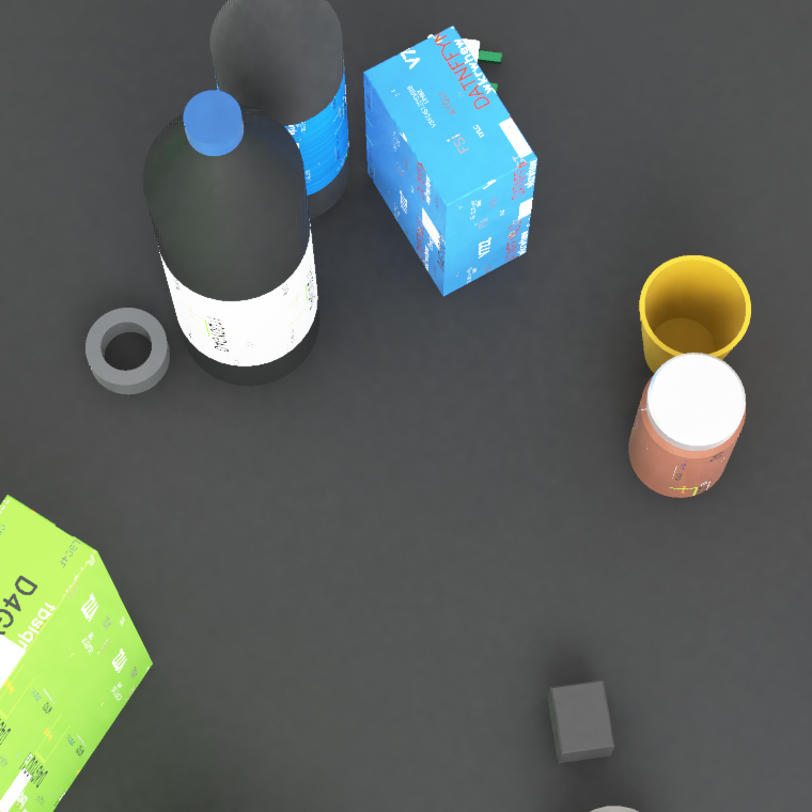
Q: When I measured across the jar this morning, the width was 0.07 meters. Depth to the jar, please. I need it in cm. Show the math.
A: Actual size = 7.0 cm (your figure)
Edges: (638, 405), (734, 443)
Apparent size = √((734 - 638)² + (443 - 405)²) = 103 px
Focal length ≈ 2460 px
Depth = focal length · actual size / apparent size = 2460 · 7.0 / 103 = 167.2 cm
